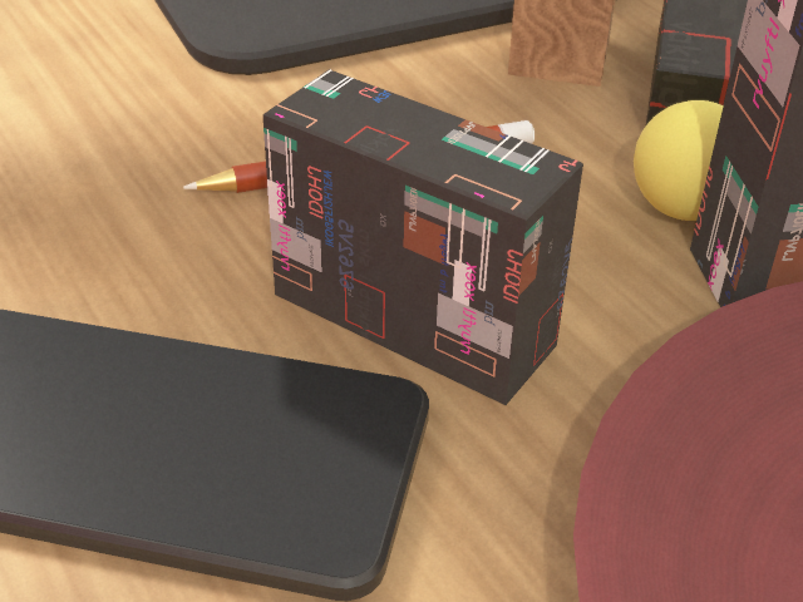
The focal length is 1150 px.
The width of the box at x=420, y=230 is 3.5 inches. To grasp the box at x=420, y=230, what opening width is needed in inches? 3.5 inches
